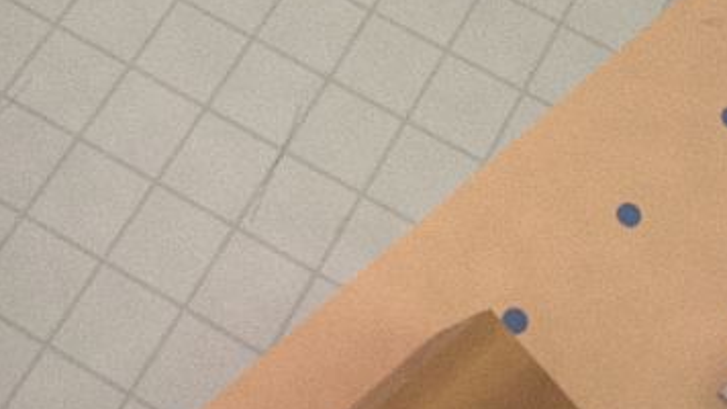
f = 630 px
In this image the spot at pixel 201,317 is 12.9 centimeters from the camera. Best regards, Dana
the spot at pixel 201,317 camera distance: 12.9 centimeters
